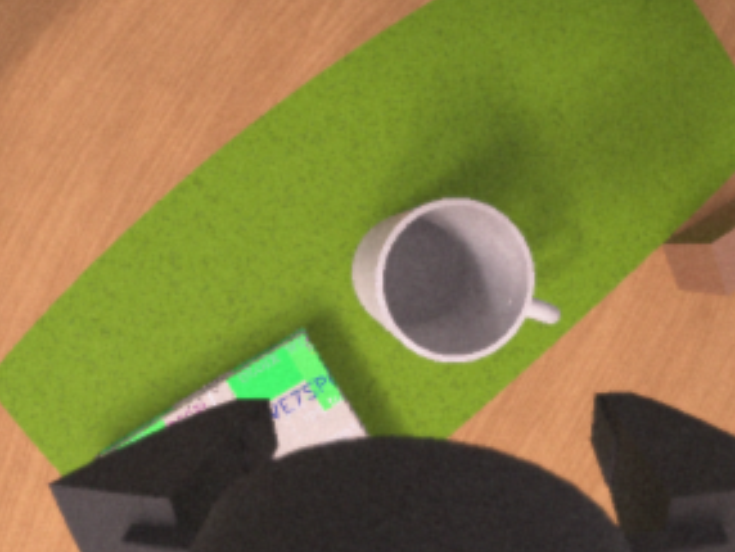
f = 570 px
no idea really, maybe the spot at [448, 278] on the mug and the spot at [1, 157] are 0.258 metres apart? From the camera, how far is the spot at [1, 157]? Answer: 0.331 metres
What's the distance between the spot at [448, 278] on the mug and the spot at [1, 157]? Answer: 0.32 metres
